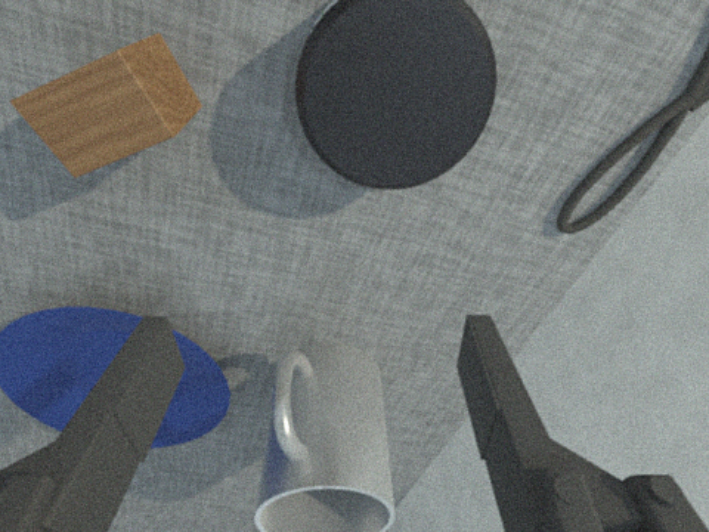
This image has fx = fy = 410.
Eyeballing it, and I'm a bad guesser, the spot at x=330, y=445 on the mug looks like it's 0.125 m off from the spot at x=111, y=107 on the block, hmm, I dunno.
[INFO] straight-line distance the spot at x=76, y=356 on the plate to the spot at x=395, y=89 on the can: 0.289 m.
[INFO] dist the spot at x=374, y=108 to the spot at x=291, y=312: 0.159 m.
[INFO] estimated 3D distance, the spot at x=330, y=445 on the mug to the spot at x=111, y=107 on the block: 0.202 m.
